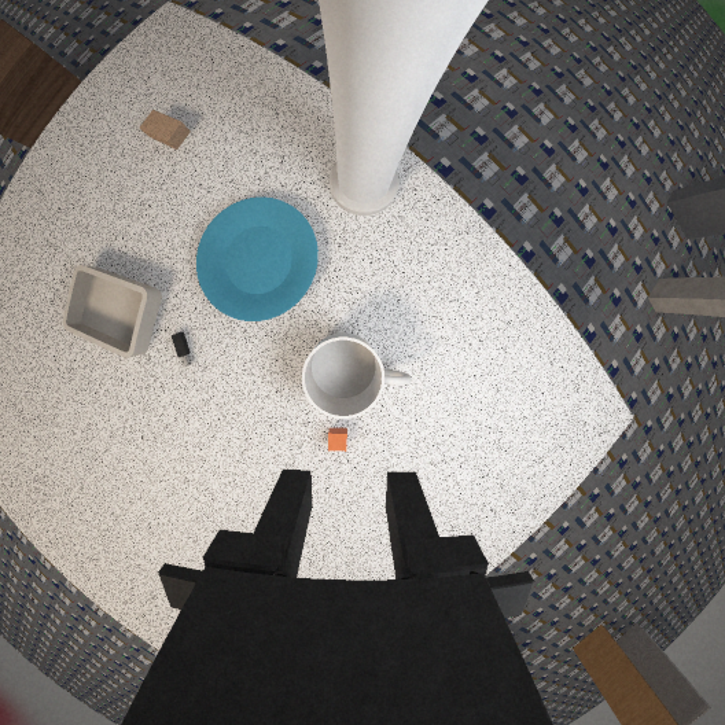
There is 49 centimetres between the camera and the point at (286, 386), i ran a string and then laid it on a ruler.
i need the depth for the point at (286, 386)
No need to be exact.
49 centimetres
